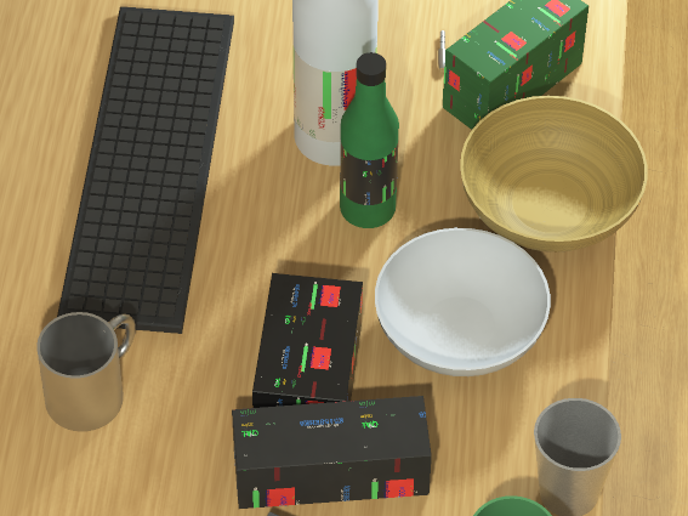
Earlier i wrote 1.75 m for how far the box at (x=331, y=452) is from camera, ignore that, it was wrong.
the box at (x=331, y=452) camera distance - 2.52 m
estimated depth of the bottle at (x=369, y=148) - 2.67 m
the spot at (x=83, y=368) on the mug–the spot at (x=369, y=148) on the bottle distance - 0.37 m
